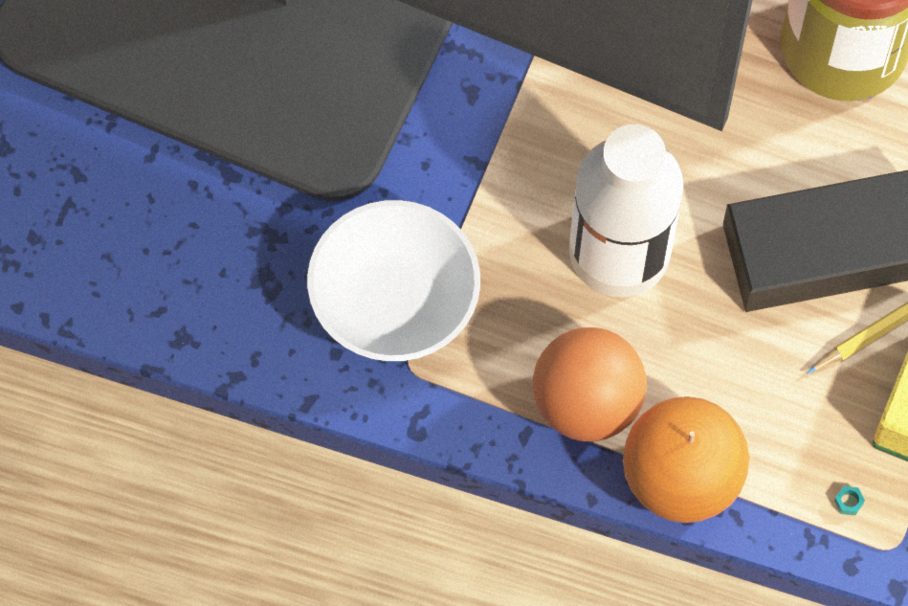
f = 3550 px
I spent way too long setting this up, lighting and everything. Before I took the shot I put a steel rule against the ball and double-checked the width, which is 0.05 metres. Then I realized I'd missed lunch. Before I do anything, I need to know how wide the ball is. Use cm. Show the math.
Actual size ≈ 5.0 cm (your figure)
Answer: 5.0 cm
